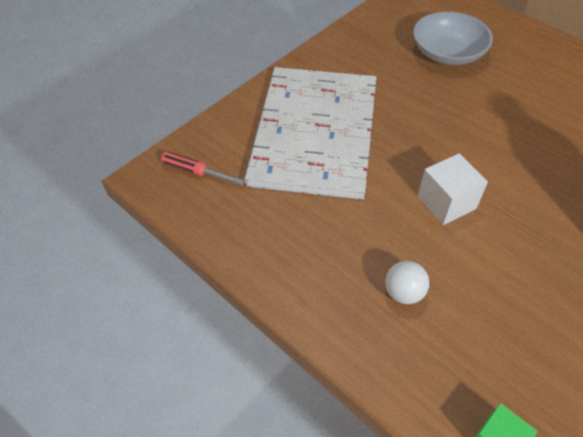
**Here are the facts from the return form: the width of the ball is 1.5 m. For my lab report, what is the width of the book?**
It's about 5.2 inches across.

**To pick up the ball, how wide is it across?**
I think there's been a mix-up: it looks like 1.5 inches, not 1.5 m.

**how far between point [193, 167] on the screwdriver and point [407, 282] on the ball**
approx 10.6 inches

